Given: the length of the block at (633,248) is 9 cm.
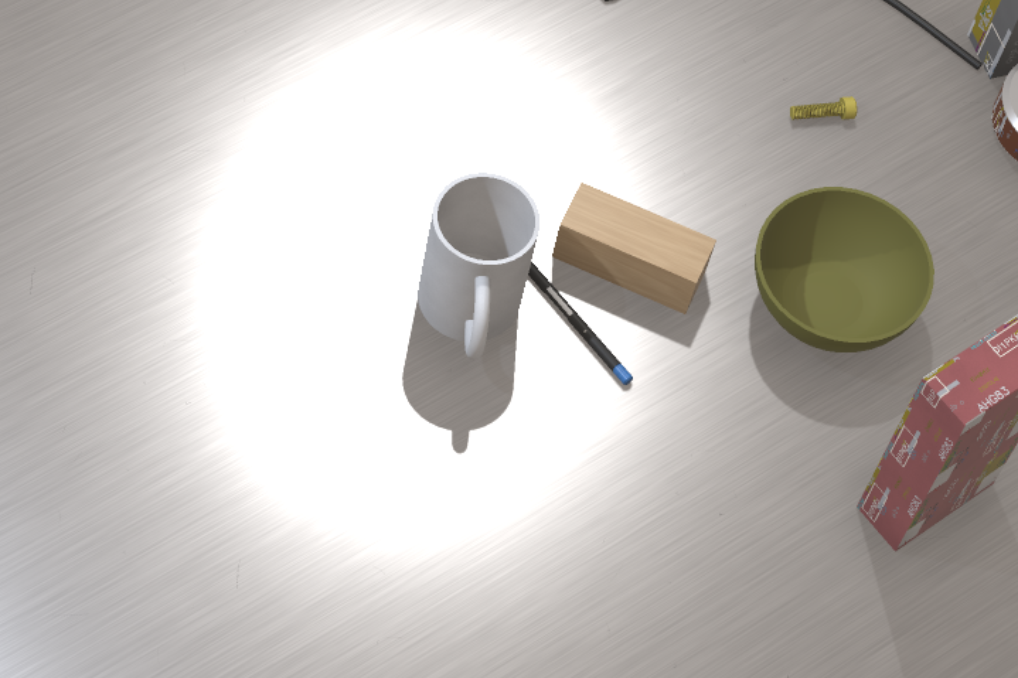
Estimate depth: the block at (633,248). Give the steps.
Real size = 9.0 cm (given)
Endpoints: (563, 218), (701, 277)
Apparent size = √((701 − 563)² + (277 − 218)²) = 150 px
Focal length ≈ 2890 px
Distance from the camera = focal length × real size / apparent size = 2890 × 9.0 / 150 = 173.4 cm
